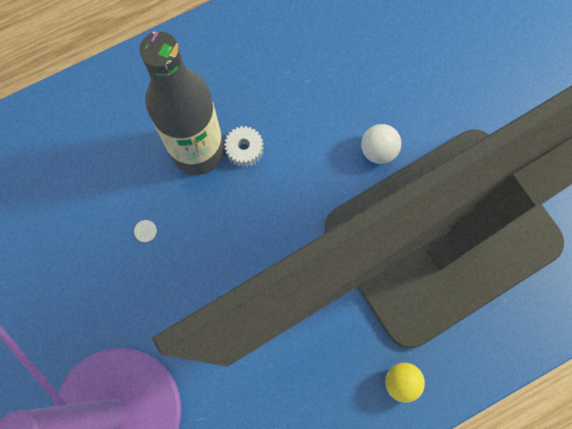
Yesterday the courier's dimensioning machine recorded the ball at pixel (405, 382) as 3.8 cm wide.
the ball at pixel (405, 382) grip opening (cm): 3.8
